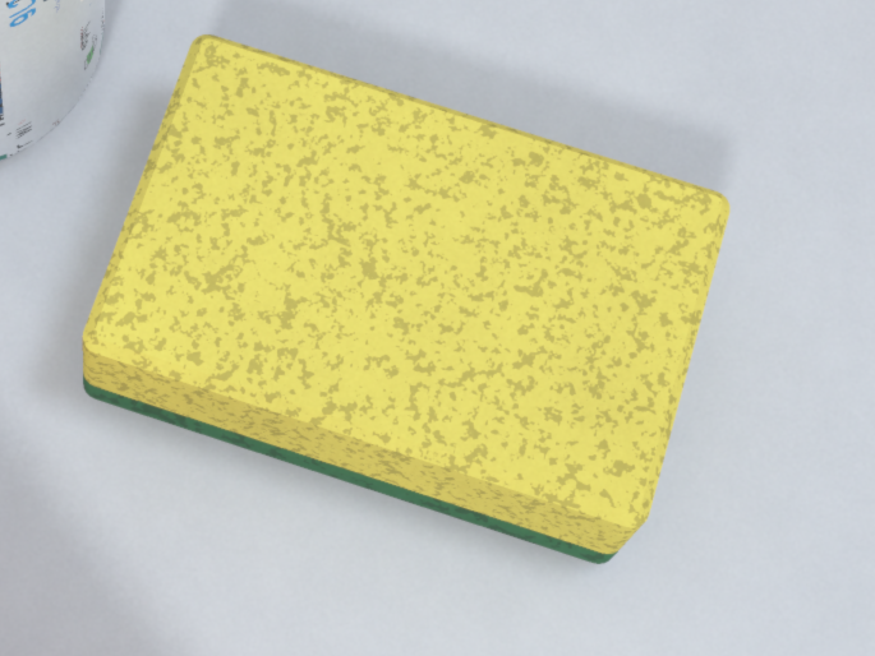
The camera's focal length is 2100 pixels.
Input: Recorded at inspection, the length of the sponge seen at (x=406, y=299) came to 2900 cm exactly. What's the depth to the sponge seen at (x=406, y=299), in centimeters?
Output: 36 cm
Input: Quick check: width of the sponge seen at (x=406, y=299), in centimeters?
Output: 7 cm
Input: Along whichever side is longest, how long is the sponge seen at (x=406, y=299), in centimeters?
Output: I think there's been a mix-up: it looks like 10 cm, not 2900 cm.
